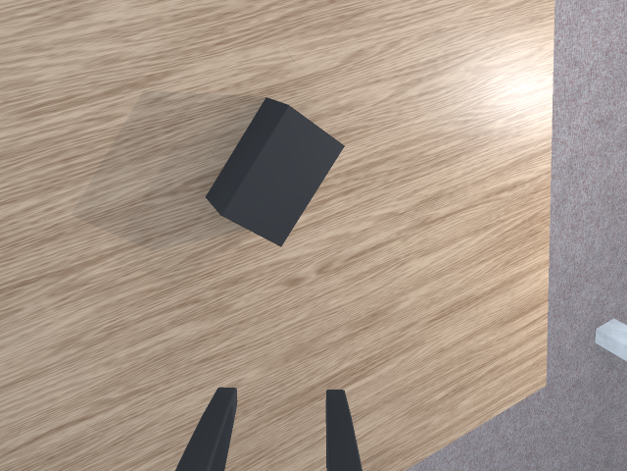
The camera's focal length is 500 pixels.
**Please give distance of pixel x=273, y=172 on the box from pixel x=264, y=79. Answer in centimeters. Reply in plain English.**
It comes to 8.8 centimeters.

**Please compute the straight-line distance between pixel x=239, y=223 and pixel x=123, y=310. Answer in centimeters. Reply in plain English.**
I get 14.3 centimeters.

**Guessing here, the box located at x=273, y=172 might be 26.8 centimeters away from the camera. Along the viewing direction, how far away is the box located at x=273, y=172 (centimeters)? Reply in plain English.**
Estimated at 41.5 centimeters.

